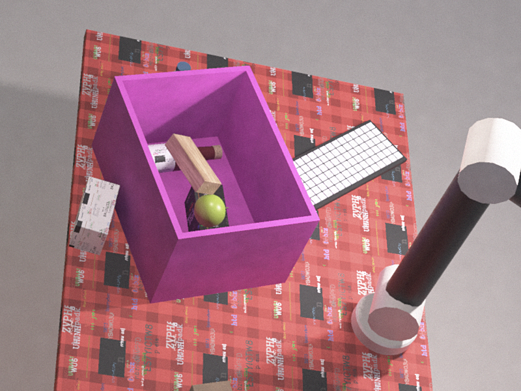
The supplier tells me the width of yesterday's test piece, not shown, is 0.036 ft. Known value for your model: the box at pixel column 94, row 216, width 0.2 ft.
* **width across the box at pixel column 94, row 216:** 0.2 ft
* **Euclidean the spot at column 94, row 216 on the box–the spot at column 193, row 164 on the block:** 0.7 ft
